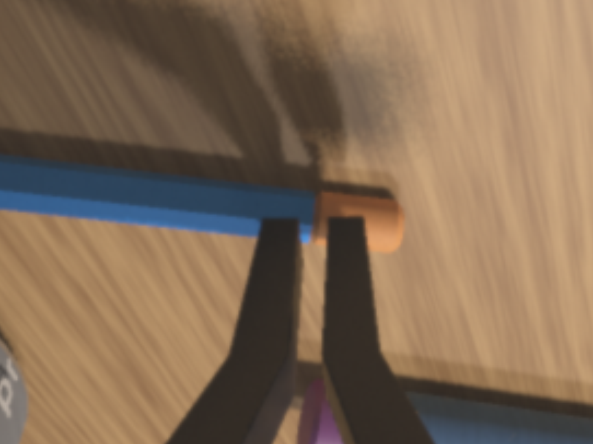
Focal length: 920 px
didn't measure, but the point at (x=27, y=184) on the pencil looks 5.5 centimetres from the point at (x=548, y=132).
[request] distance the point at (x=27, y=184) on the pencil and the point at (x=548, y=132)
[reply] Estimated: 6.9 centimetres.
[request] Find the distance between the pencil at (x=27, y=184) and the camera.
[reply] It's 12.5 centimetres away.
